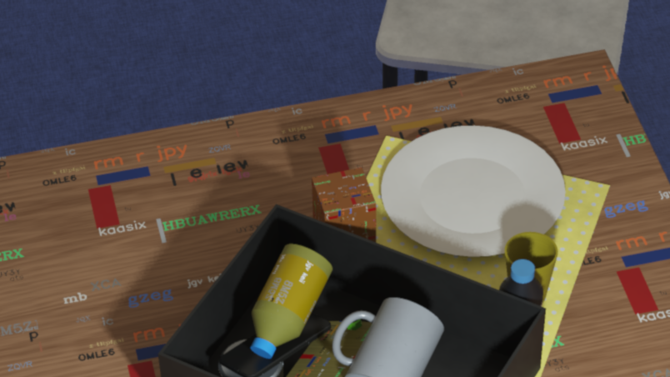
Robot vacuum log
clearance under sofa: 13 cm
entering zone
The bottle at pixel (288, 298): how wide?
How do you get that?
Distance from the camera ≈ 262.2 cm
Edge pixels: (262, 291), (309, 315)
Apparent size = √((309 − 262)² + (315 − 291)²) = 53 px
Focal length ≈ 2040 px
True size = distance from the camera × apparent size ÷ focal length = 262.2 × 53 ÷ 2040 = 6.8 cm
